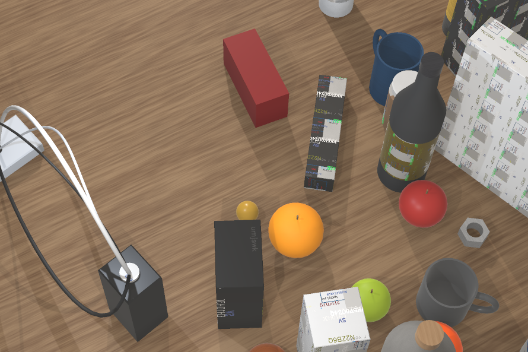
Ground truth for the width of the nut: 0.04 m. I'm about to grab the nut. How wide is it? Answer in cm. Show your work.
Real size ≈ 4.0 cm (as stated)
So the width is 4.0 cm.
